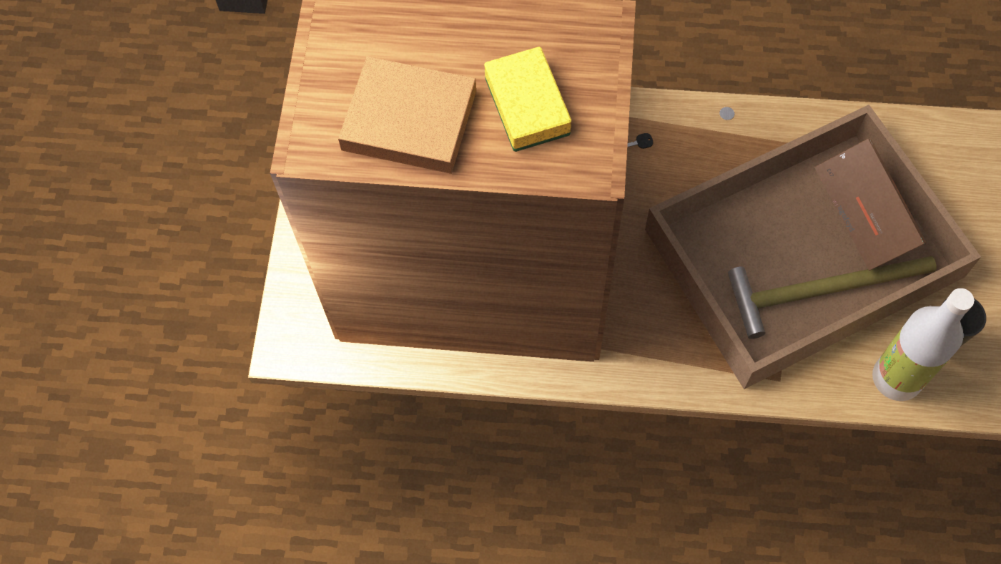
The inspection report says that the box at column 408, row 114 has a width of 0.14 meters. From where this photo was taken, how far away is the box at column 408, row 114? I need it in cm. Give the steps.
Physical span ≈ 14.0 cm (given)
Edges: (351, 102), (465, 126)
Span in the image = sqrt((465 - 351)^2 + (126 - 102)^2) = 116 px
Focal length ≈ 1240 px
Depth = focal length * physical span / span in the image = 1240 * 14.0 / 116 = 149.7 cm
